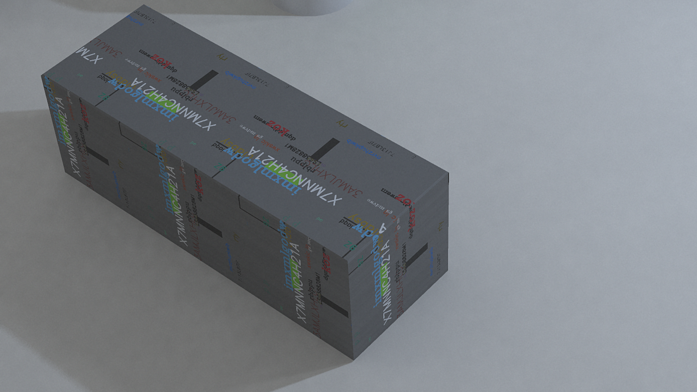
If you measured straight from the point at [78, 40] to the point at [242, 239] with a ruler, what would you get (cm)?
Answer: Looks like 24 cm.
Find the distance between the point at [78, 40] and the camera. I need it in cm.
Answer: 89 cm or so.
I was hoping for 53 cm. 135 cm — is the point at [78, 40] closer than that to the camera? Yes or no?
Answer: Yes.
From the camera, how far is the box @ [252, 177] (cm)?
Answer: That's 70 cm.
